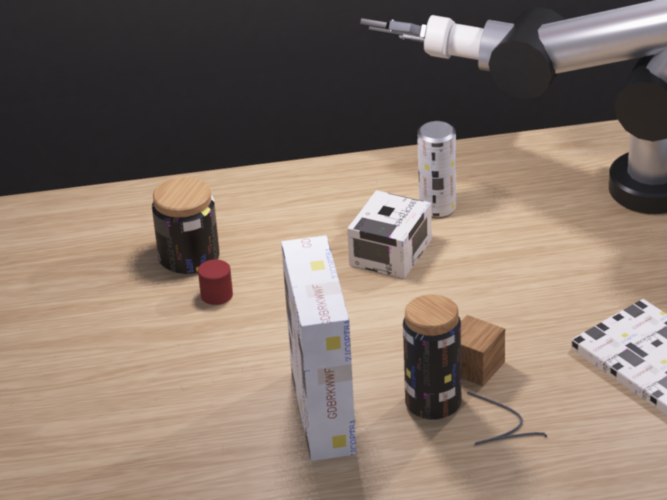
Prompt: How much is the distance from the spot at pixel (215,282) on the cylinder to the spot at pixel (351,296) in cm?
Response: approx. 18 centimetres

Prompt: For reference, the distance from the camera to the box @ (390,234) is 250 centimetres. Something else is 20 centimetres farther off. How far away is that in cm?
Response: 270 centimetres

